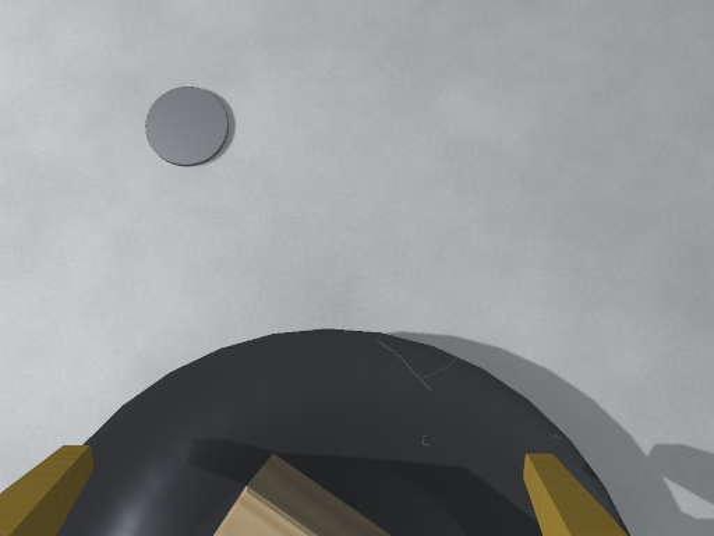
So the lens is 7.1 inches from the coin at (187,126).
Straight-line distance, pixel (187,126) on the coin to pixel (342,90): 1.9 inches.
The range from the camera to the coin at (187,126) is 7.1 inches.
